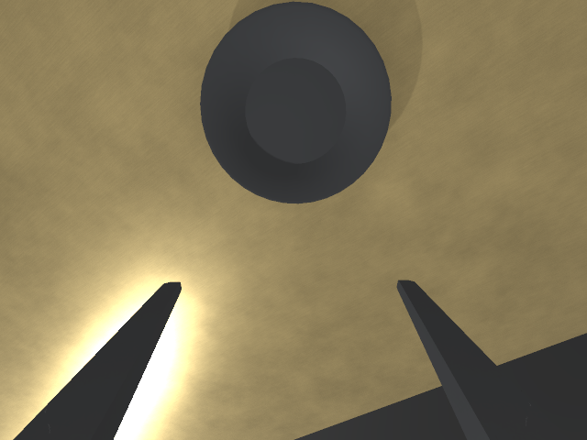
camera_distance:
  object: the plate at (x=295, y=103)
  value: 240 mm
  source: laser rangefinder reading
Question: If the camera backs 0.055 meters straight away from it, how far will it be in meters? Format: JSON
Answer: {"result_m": 0.295}

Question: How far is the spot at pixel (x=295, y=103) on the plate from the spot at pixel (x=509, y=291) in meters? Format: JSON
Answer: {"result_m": 0.325}

